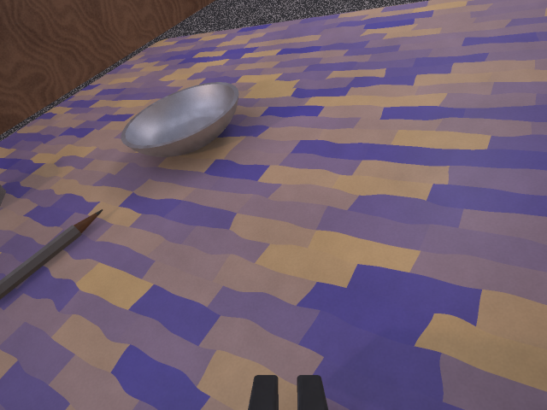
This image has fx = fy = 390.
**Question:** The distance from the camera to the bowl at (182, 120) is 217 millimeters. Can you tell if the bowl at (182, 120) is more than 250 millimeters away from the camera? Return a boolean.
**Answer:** False

